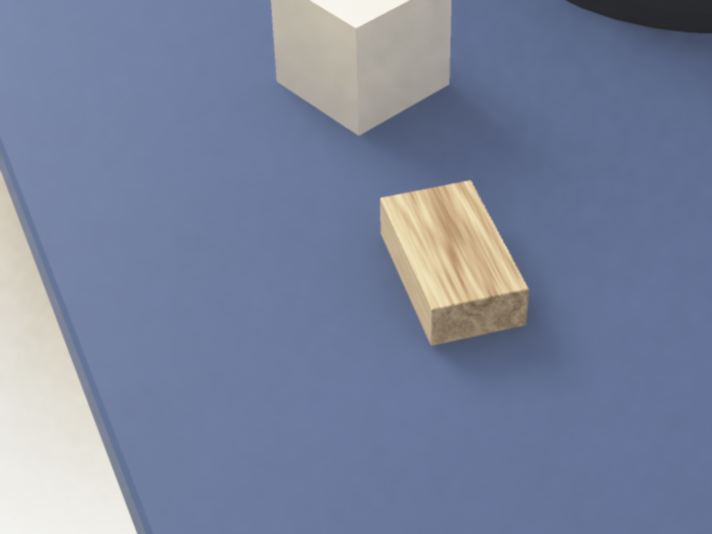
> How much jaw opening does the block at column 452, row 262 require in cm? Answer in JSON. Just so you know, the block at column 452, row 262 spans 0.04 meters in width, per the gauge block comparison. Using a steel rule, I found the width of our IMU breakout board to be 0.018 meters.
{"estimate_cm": 4}
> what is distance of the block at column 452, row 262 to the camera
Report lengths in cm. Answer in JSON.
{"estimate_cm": 56.1}
